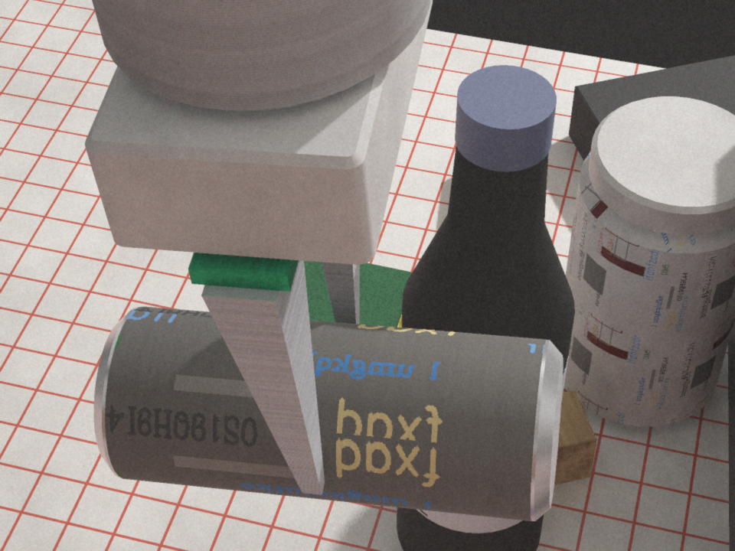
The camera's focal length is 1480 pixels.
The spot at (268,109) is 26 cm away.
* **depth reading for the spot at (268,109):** 26 cm.
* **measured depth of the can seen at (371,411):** 36 cm.
